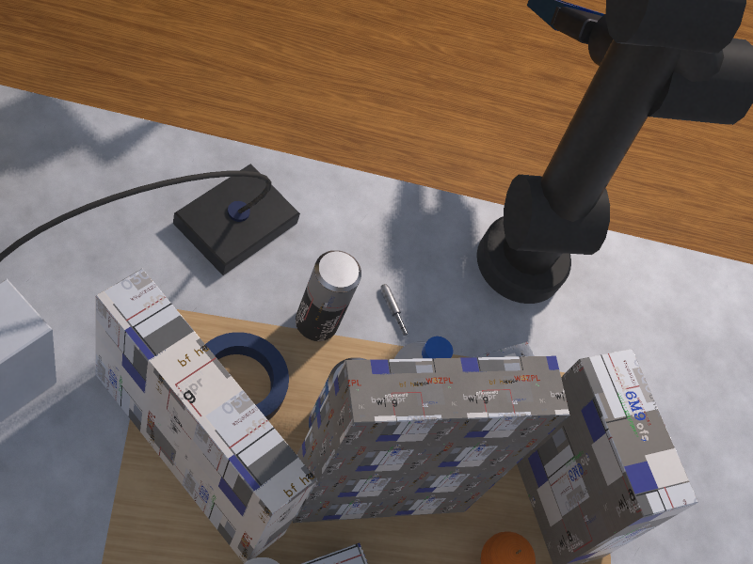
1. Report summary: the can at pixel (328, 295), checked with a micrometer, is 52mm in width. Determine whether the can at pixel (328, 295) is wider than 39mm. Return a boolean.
True
